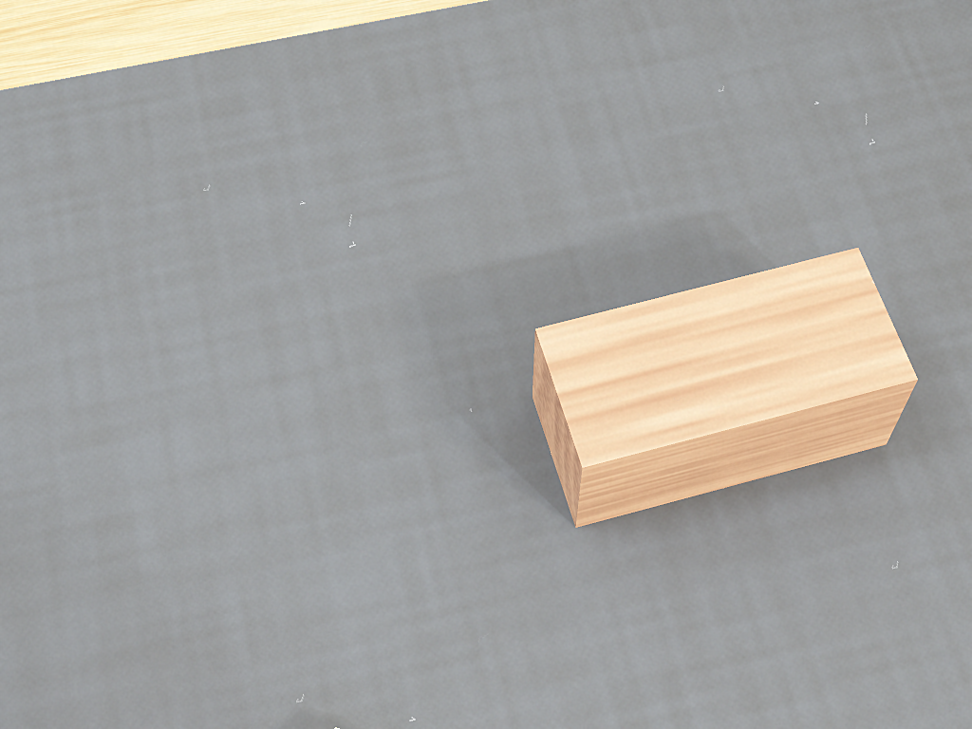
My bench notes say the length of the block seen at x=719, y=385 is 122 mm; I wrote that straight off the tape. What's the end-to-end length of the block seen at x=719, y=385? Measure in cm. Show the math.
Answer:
Actual size ≈ 12.2 cm (as stated)
There's nothing to calculate: the length is 12.2 cm.
